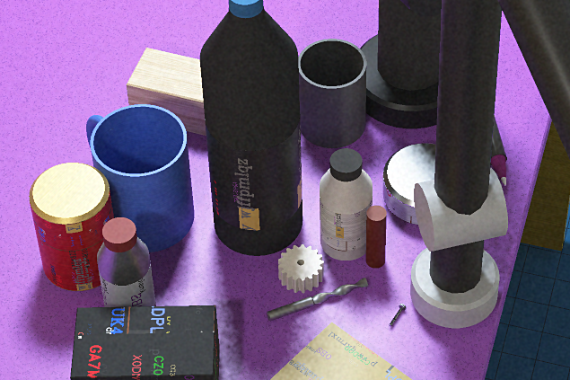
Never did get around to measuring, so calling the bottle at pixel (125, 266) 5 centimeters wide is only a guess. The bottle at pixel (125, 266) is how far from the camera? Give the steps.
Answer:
Physical size ≈ 4.7 cm
Endpoints: (97, 266), (149, 260)
Apparent size = √((149 − 97)² + (266 − 260)²) = 52 px
Focal length ≈ 1760 px
Depth = focal length × physical size ÷ apparent size = 1760 × 4.7 ÷ 52 = 159.1 cm
